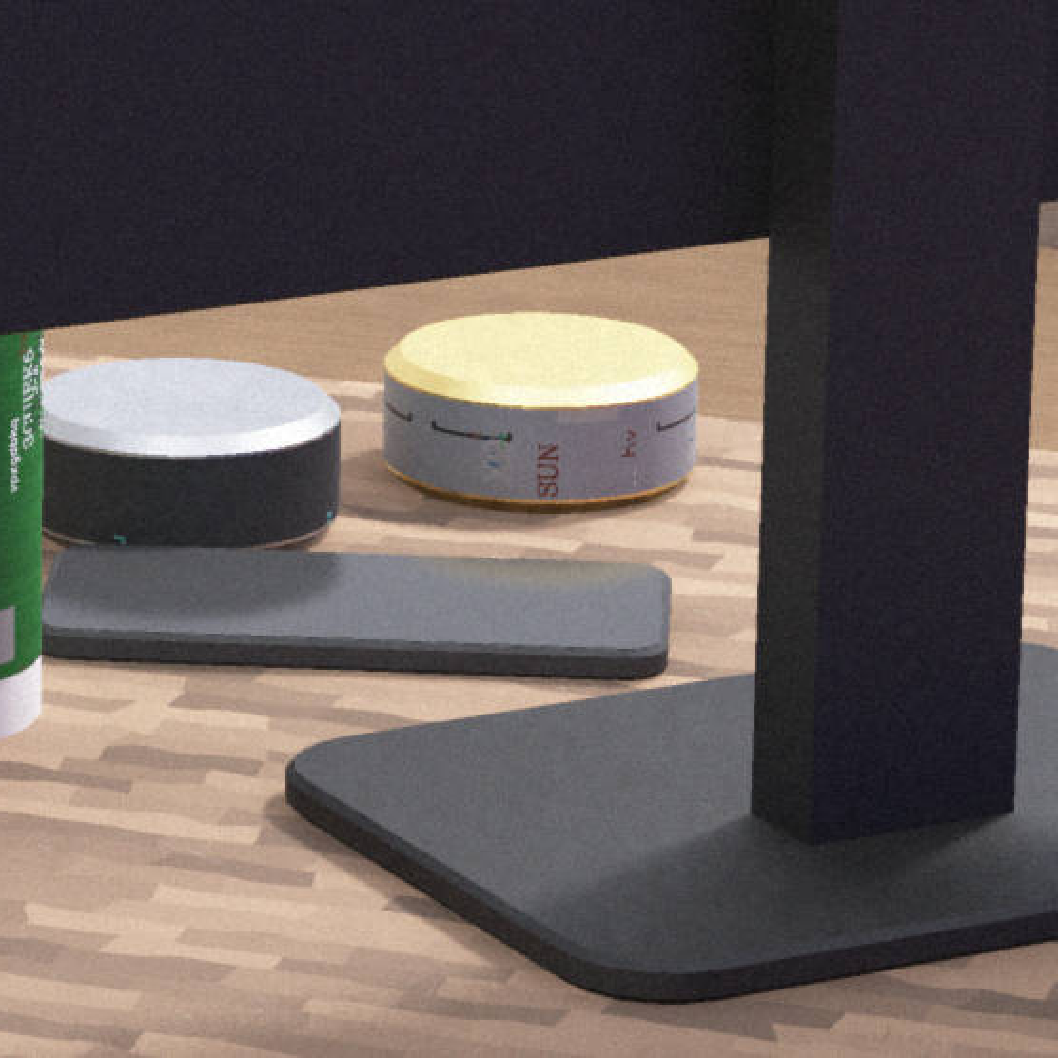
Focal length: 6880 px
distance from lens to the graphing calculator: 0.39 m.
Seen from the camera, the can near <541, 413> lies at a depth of 1.84 m.
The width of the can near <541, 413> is 0.08 m.
